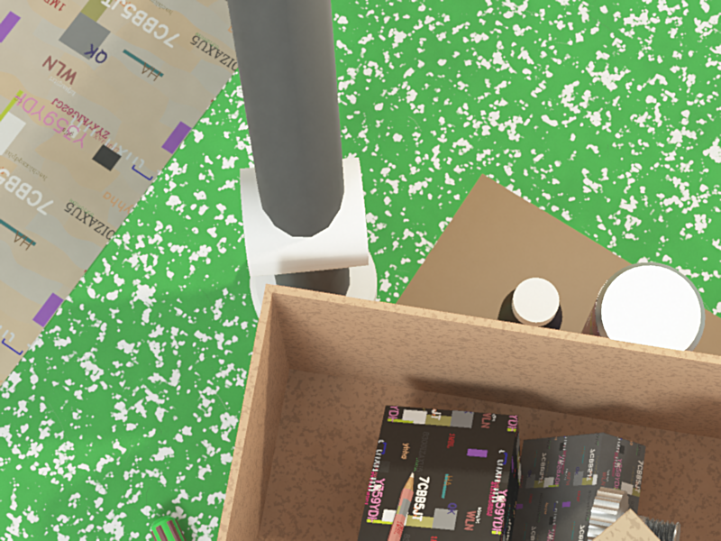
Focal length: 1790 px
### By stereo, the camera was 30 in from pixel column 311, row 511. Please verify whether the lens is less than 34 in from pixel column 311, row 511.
Yes

